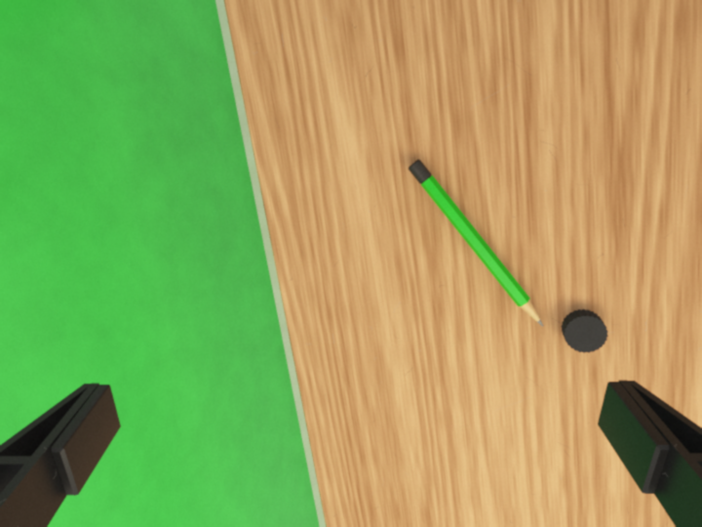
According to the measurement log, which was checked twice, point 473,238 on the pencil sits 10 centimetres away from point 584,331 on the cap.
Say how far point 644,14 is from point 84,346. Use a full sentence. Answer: A string stretched from point 644,14 to point 84,346 would measure 67.9 centimetres.
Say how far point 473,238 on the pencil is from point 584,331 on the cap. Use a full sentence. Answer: The segment joining point 473,238 on the pencil and point 584,331 on the cap has a length of 10 centimetres.
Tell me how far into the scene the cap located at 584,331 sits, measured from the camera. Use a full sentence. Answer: The z-distance from the camera to the cap located at 584,331 is 33.7 centimetres.
